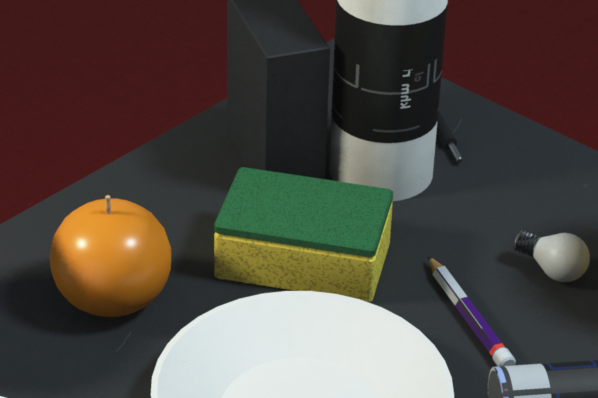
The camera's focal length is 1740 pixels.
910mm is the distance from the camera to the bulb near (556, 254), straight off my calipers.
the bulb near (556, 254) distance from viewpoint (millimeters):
910
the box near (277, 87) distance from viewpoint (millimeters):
937
